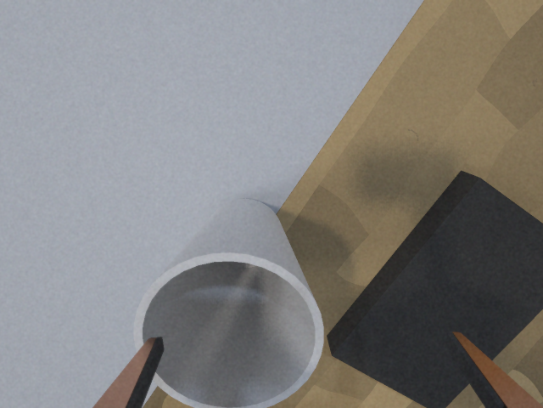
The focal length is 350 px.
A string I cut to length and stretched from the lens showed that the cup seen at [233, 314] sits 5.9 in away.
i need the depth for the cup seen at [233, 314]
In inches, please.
5.9

